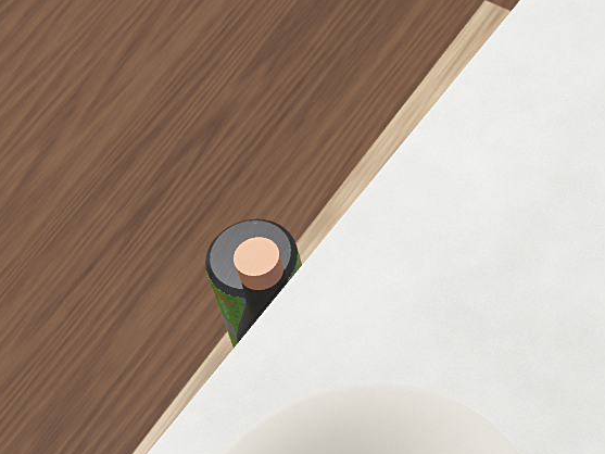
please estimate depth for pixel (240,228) 1.739 meters.
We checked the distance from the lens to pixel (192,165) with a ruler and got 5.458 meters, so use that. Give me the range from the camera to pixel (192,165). 5.458 meters.
